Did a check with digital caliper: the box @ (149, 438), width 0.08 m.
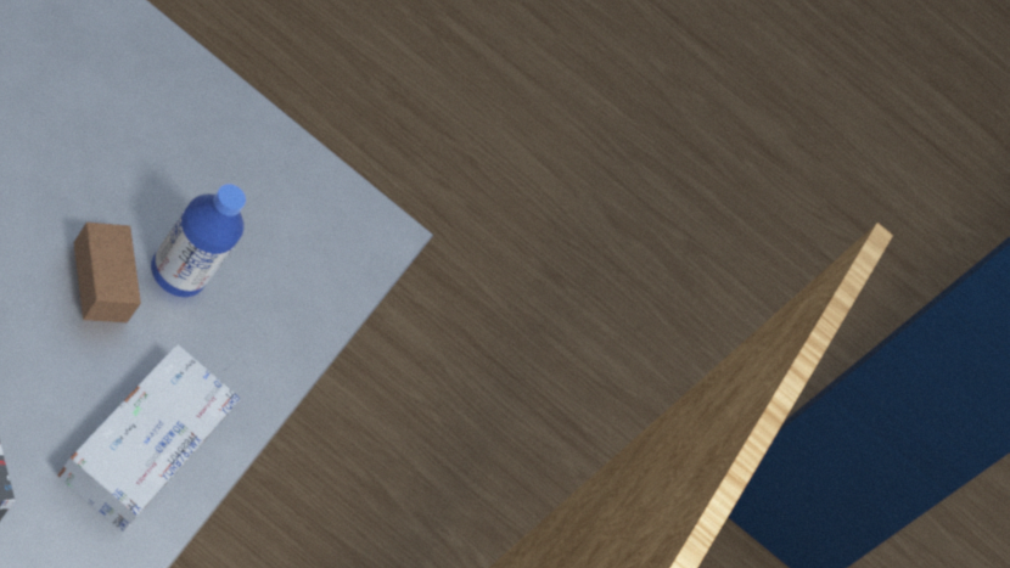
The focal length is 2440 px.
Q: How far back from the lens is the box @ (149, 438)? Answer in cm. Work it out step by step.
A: Physical size = 8.0 cm (given)
Opposite edges: (117, 408), (180, 465)
Size in the image = √((180 - 117)² + (465 - 408)²) = 85 px
Distance = focal length × physical size / size in the image = 2440 × 8.0 / 85 = 229.6 cm
